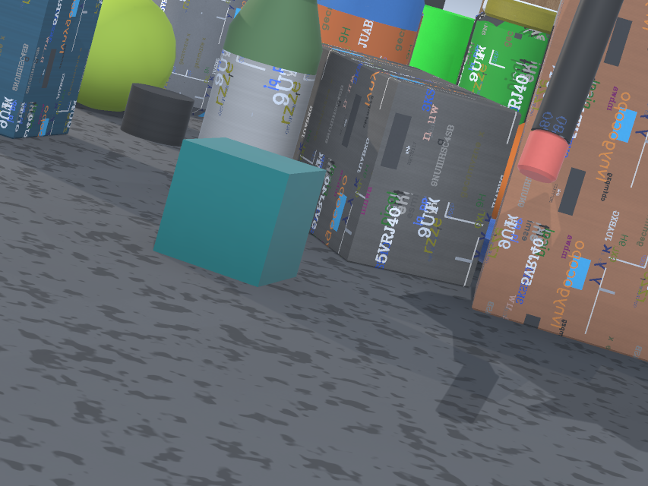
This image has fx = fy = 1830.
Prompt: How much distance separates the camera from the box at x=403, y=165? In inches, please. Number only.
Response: 30.8

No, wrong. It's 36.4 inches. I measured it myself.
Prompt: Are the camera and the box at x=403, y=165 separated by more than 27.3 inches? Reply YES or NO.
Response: YES

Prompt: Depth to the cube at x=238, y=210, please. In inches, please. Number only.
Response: 31.6

